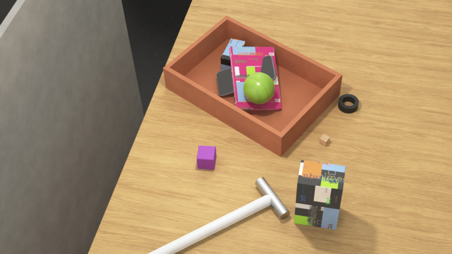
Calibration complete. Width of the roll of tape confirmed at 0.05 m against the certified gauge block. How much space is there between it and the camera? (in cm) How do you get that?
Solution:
Actual span = 5.0 cm (as stated)
Endpoints: (338, 102), (358, 105)
Span in the image = sqrt((358 - 338)**2 + (105 - 102)**2) = 20 px
Focal length ~ 670 px
Depth = focal length * actual span / span in the image = 670 * 5.0 / 20 = 167.5 cm
